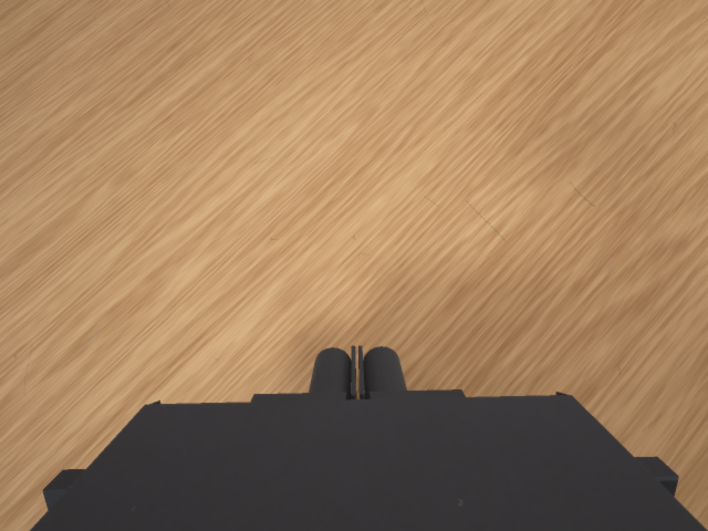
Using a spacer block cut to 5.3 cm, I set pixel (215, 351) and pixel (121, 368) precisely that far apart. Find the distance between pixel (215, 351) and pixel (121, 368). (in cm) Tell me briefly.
You said it's 5.3 cm.

